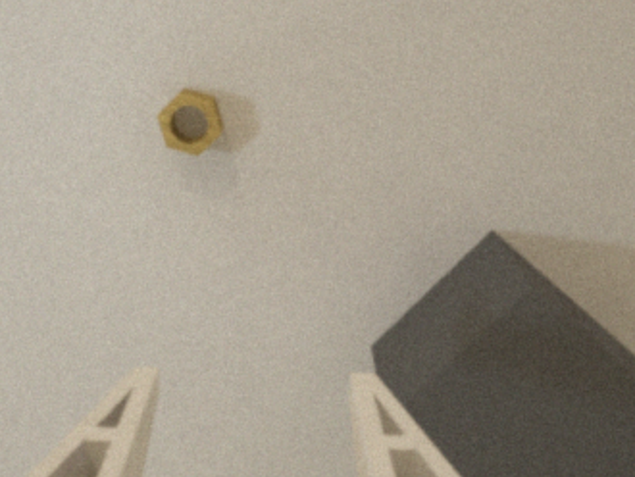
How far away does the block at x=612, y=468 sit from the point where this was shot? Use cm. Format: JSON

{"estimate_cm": 16.6}

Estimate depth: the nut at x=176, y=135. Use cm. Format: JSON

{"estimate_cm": 16.7}

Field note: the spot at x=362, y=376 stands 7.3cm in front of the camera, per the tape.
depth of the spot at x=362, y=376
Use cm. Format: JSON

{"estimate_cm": 7.3}

